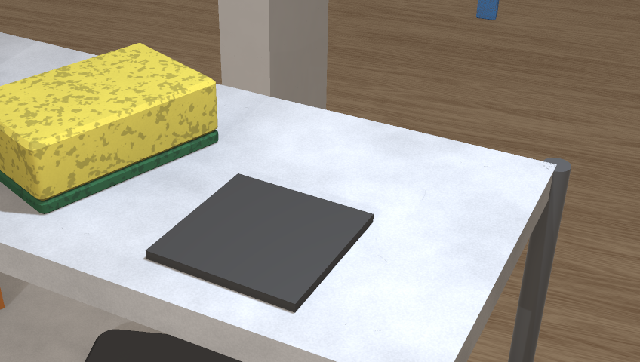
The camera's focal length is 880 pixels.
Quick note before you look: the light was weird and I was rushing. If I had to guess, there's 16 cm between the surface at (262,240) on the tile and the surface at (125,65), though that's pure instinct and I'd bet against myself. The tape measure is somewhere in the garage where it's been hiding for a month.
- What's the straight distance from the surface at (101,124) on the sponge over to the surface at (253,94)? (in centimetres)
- Straight line: 11.6 centimeters.
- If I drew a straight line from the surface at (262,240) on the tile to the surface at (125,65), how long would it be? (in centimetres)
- Approximately 12.6 centimeters.
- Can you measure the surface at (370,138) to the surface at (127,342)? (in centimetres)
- Straight line: 18.5 centimeters.
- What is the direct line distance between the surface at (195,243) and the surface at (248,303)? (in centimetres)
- Roughly 3.9 centimeters in a straight line.
